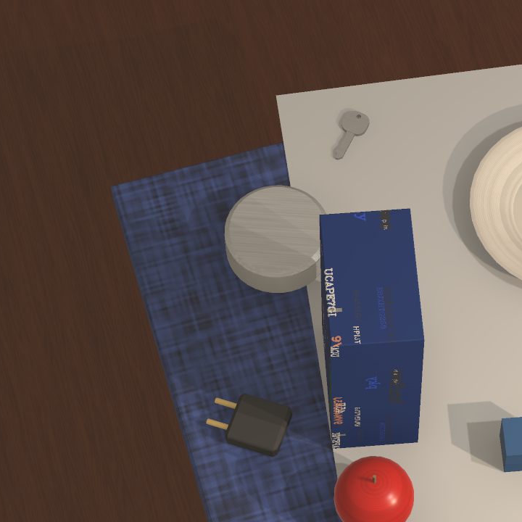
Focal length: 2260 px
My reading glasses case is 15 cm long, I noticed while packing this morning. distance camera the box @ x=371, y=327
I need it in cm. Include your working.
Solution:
Actual size ≈ 7.2 cm
Endpoints: (323, 332), (422, 324)
Size in pixels = √((422 − 323)² + (332 − 324)²) = 99 px
Depth = focal length × actual size / size in pixels = 2260 × 7.2 / 99 = 164.4 cm
